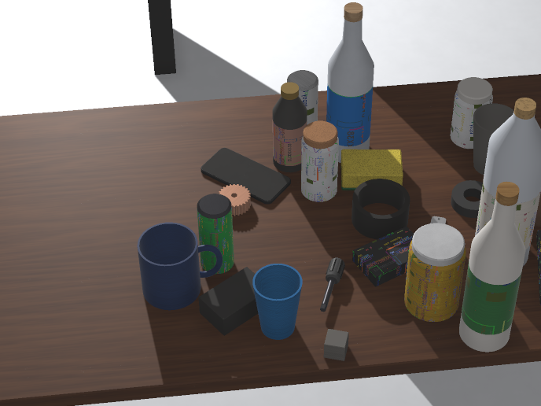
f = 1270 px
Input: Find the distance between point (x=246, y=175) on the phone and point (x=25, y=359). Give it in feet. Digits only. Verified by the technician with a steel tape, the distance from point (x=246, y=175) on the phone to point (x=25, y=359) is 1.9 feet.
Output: 1.9
